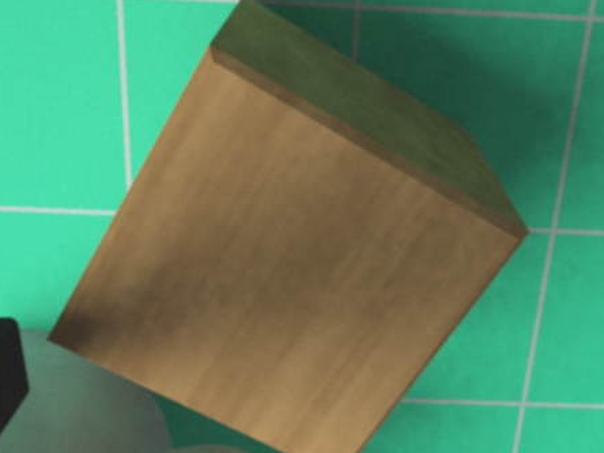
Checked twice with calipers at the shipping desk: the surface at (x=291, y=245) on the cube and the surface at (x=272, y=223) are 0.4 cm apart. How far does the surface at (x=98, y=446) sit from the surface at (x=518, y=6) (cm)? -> The 3D distance between the surface at (x=518, y=6) and the surface at (x=98, y=446) comes to 11.2 cm.
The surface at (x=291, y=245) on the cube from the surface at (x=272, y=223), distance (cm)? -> The direct distance between the surface at (x=291, y=245) on the cube and the surface at (x=272, y=223) works out to 0.4 cm.
